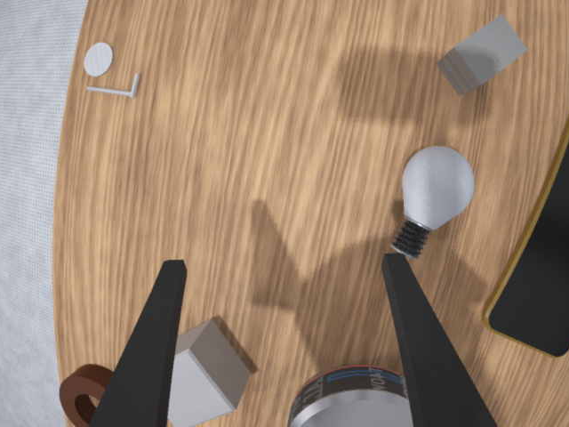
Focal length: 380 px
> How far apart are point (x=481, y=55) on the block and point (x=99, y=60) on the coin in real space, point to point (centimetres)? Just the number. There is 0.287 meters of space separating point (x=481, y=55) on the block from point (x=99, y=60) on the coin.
28.7
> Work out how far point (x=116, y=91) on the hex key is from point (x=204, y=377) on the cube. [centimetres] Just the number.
22.6
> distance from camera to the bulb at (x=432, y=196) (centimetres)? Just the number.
21.1
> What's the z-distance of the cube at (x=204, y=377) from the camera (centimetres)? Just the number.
23.3
